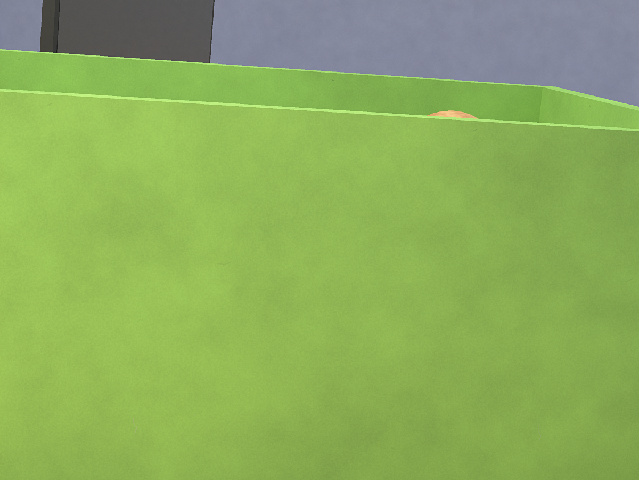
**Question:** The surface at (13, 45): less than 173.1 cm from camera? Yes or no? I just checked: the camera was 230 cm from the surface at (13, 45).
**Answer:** No

